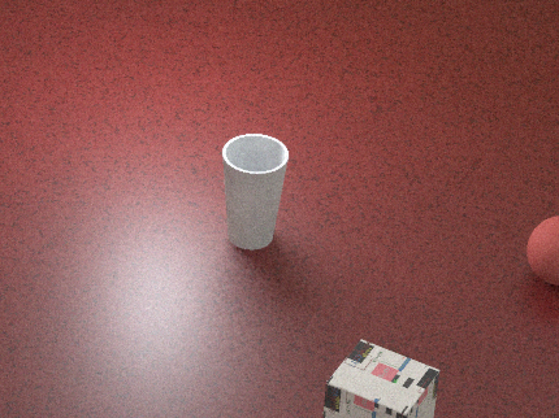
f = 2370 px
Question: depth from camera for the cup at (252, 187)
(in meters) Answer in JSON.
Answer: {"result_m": 2.44}

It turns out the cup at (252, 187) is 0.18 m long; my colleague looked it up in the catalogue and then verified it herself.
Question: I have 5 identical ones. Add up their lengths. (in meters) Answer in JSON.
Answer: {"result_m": 0.9}

